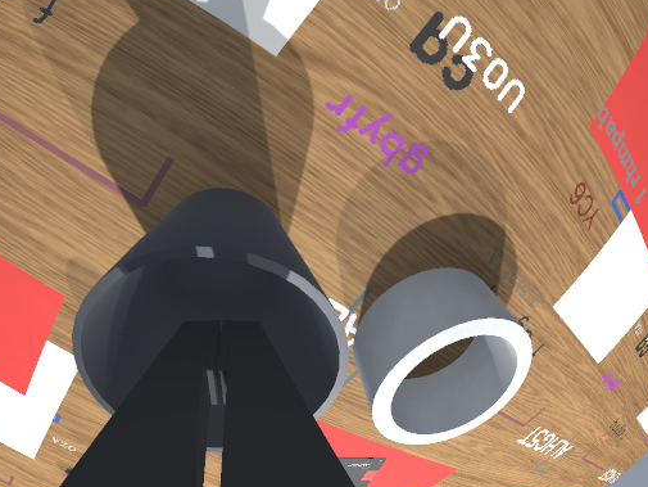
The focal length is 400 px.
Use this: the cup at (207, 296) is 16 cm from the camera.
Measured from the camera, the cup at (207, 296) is 16 cm away.
